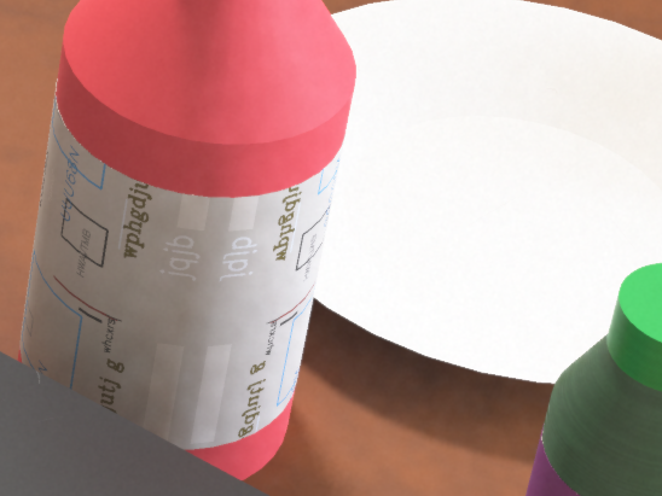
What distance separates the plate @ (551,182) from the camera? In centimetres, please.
109.6
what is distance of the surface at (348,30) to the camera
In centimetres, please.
111.3
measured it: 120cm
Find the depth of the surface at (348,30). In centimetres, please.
120
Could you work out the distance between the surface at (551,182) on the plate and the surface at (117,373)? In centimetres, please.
19.5
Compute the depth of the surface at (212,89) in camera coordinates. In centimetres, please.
98.5
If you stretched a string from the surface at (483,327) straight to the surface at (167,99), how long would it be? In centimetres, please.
17.1
